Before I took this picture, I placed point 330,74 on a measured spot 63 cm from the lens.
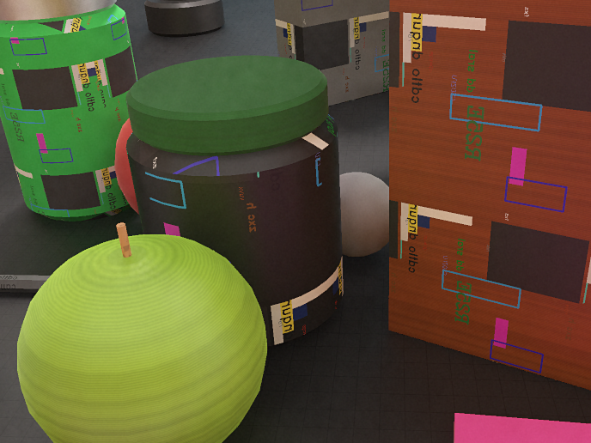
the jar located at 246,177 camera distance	28.3 cm.
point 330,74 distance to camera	63 cm.
